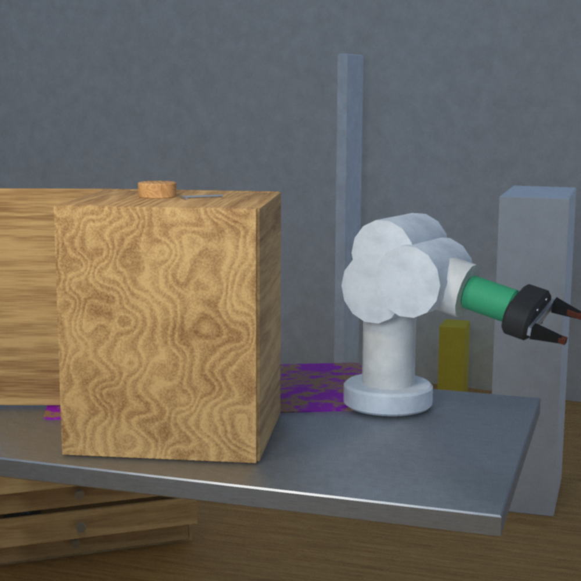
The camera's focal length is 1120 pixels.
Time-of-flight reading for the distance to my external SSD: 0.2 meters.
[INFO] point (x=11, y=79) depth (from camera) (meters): 5.8
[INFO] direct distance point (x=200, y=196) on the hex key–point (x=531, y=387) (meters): 2.1
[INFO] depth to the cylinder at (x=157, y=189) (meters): 1.6
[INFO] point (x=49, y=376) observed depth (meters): 1.8
